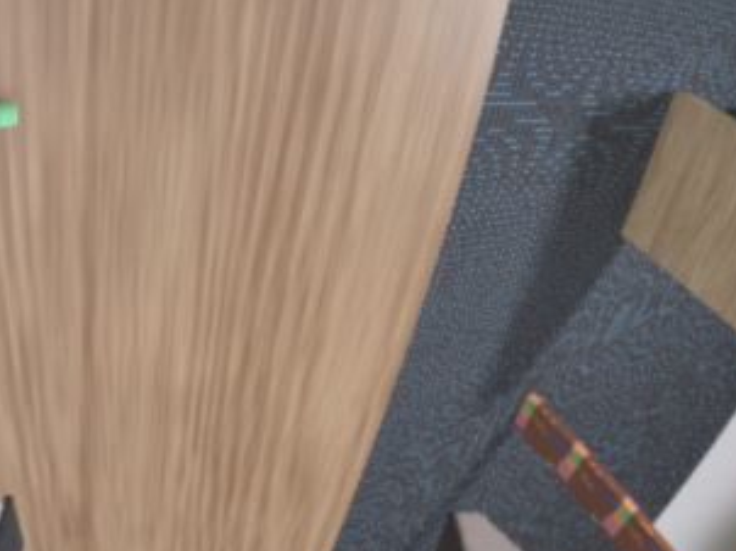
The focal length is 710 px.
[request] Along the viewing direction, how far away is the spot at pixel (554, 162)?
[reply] 172.1 cm.
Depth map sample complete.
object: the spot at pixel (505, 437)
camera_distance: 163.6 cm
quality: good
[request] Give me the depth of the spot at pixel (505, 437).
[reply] 163.6 cm.
